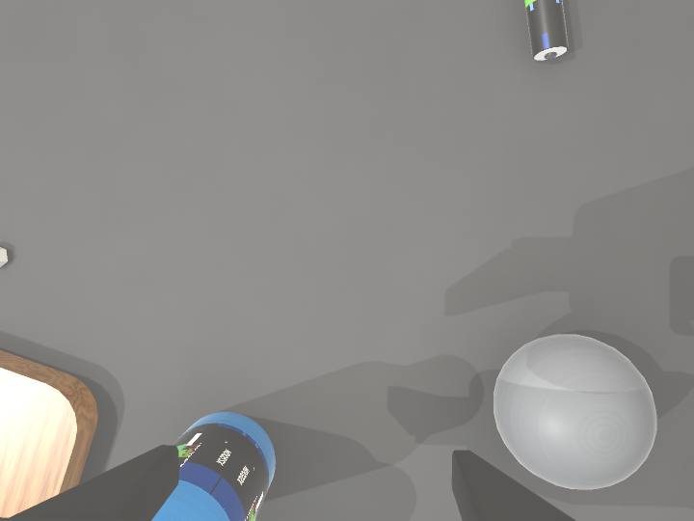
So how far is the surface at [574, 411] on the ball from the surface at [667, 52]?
16.1 centimeters
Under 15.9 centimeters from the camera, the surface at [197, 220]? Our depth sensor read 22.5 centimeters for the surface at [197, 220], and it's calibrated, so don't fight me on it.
No
